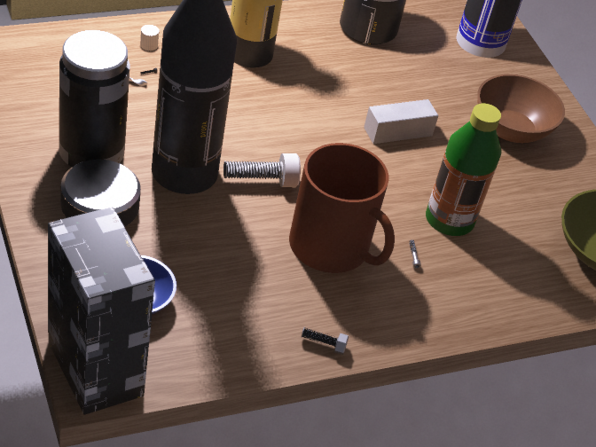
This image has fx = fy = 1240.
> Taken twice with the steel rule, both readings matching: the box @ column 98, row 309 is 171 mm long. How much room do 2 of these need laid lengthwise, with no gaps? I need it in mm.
342 mm
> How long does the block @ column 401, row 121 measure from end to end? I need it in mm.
78 mm
